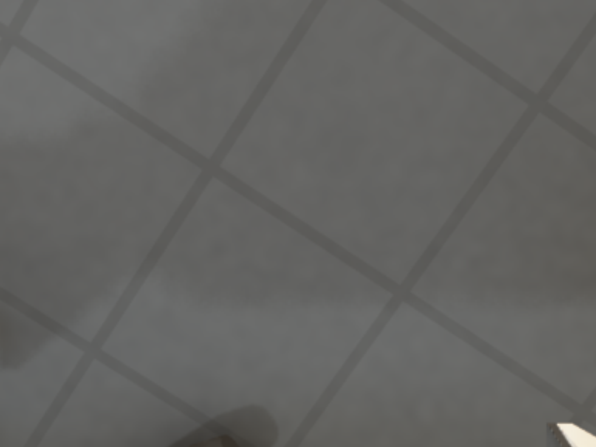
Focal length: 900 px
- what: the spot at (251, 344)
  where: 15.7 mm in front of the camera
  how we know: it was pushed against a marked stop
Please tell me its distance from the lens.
About 15.7 cm, going by the photo. Is 15.7 mm a typo?
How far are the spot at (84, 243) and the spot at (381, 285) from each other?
5.1 cm
